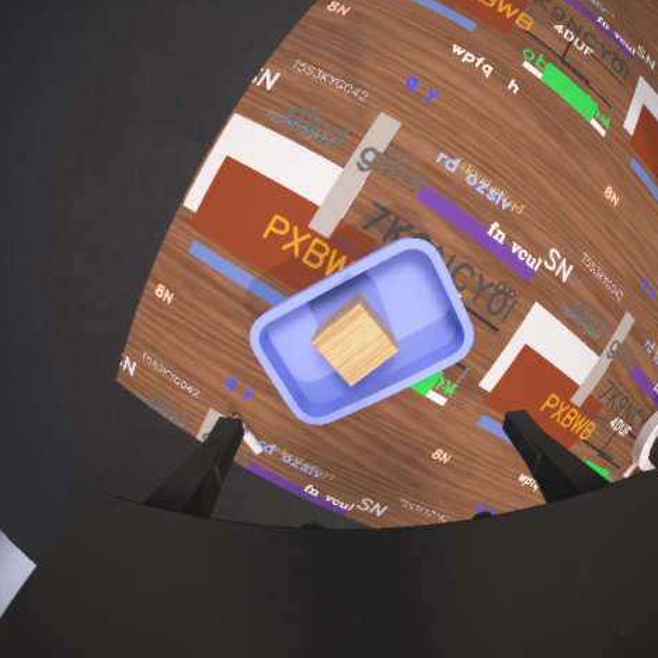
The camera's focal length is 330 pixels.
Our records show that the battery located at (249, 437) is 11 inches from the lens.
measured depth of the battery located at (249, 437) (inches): 11
